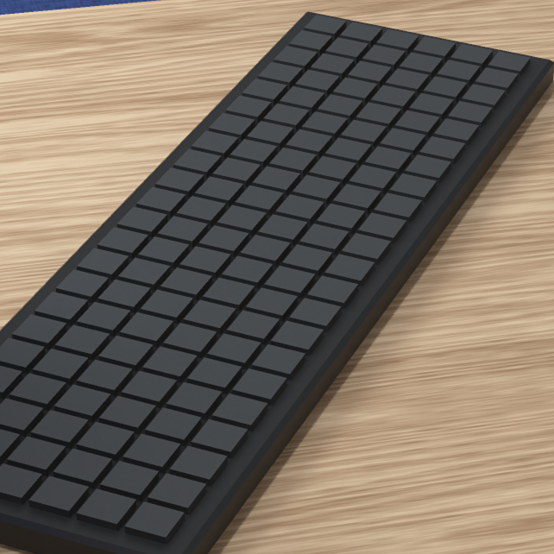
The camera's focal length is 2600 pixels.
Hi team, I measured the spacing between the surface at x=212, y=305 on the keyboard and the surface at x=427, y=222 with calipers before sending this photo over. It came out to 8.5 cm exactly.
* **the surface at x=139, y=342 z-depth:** 74.3 cm
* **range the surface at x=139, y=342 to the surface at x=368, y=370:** 6.8 cm
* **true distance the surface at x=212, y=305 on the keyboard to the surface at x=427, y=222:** 8.5 cm
